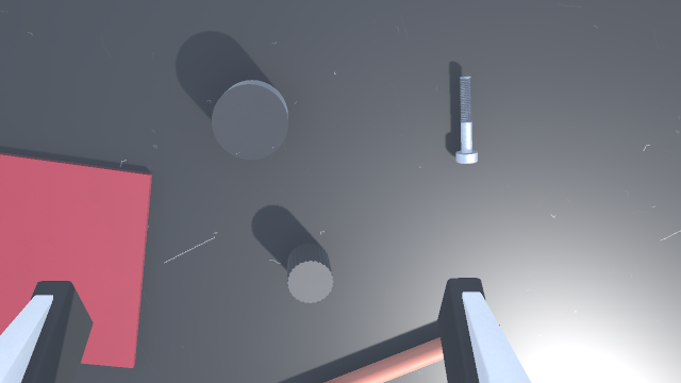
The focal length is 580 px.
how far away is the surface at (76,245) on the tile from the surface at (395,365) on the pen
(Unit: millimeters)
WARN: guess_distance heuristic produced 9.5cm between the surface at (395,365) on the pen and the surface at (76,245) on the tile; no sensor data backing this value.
About 156 millimeters
